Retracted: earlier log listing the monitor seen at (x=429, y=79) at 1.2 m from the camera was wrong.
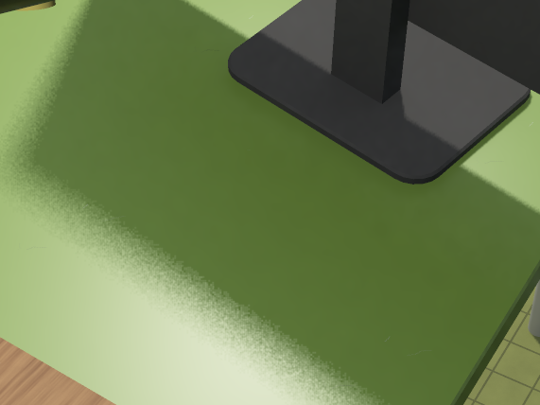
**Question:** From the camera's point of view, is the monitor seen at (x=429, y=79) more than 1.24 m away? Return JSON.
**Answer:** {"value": true}

